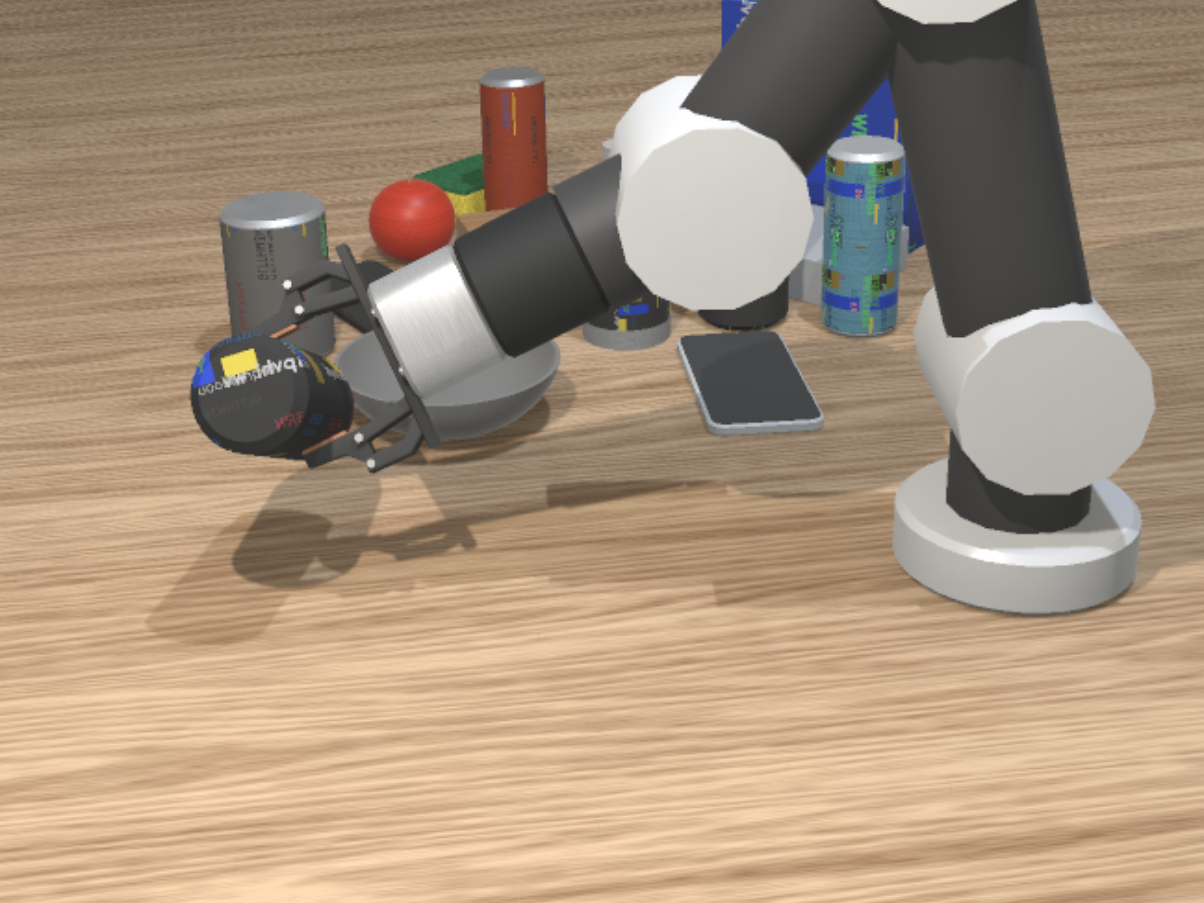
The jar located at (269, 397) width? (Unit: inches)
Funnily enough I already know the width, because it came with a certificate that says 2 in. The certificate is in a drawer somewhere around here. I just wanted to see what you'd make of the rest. 2 in
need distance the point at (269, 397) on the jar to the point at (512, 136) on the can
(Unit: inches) 21.5 in
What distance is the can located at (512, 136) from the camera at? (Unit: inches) 50.1 in
